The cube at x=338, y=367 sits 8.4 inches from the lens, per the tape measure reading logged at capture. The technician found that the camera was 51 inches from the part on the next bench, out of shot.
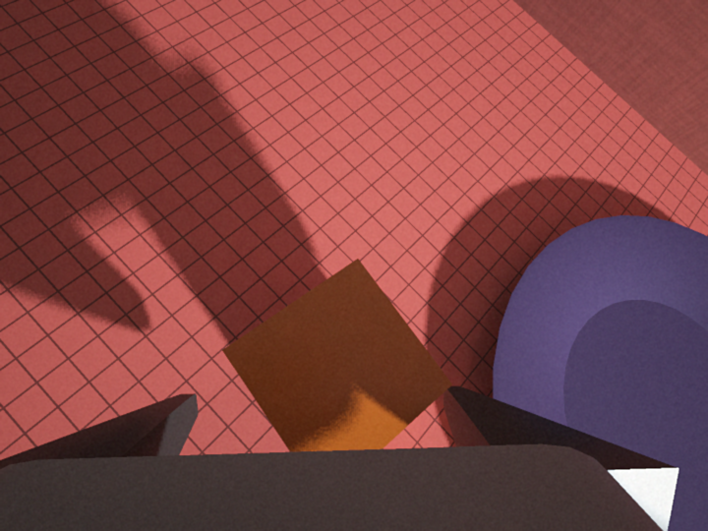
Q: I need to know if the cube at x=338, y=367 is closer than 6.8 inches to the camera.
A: No
